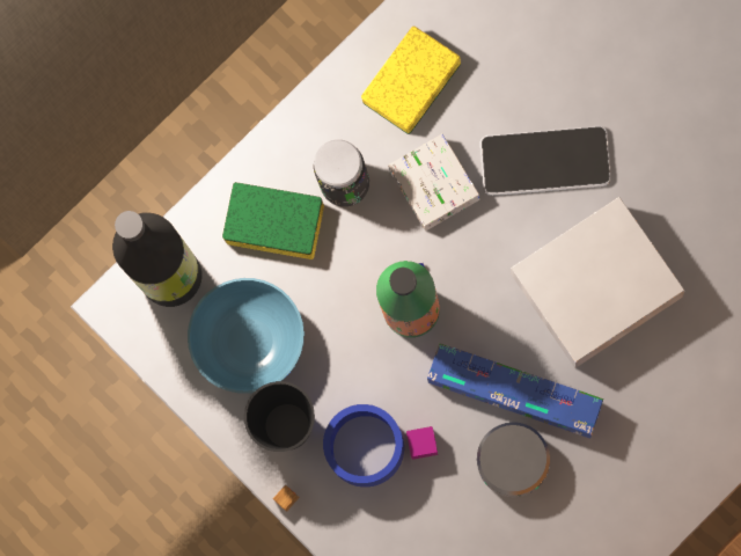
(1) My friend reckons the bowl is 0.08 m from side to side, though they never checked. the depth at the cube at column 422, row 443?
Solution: Roughly 2.75 m from the viewpoint.
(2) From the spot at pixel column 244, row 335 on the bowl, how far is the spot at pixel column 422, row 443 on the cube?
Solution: About 0.25 m, straight-line.
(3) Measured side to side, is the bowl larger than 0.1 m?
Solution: yes
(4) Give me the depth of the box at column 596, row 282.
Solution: Roughly 2.76 m from the viewpoint.
